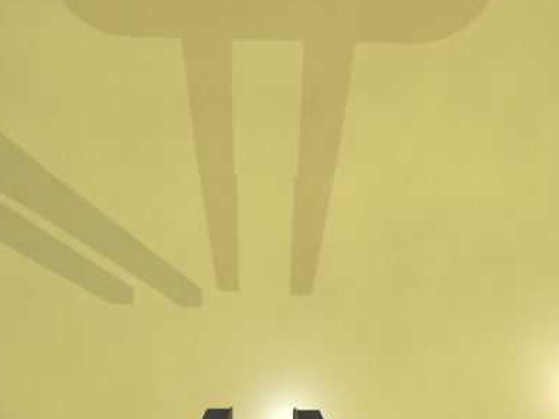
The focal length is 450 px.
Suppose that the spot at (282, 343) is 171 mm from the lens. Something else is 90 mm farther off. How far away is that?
261 mm
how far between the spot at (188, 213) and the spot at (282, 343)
approximately 62 mm
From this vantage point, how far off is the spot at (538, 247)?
approximately 167 mm
